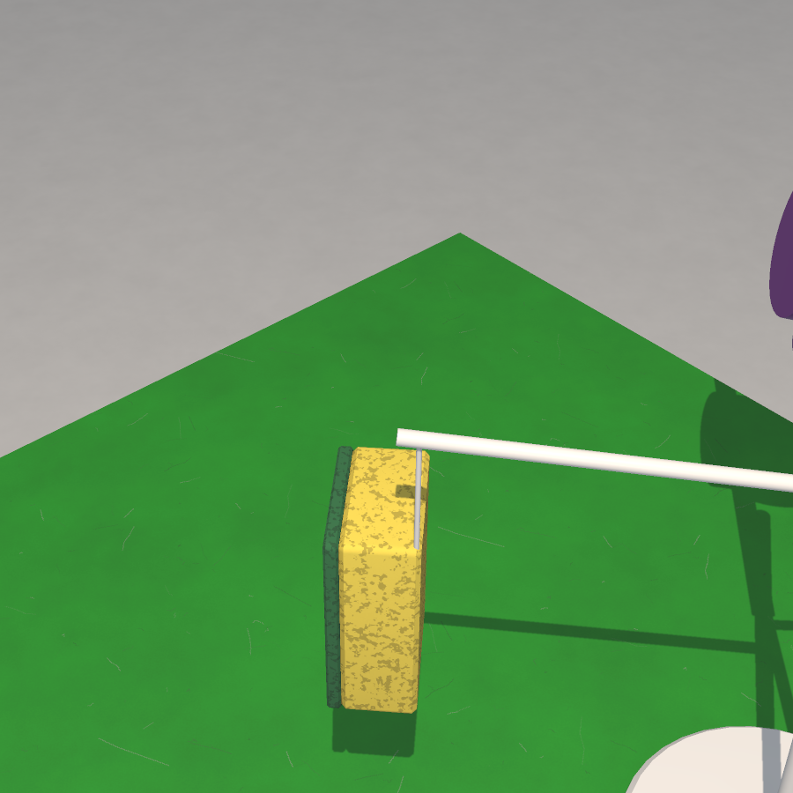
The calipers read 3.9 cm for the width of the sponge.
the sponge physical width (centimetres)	3.9
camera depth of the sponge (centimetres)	56.1
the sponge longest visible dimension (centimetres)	10.9
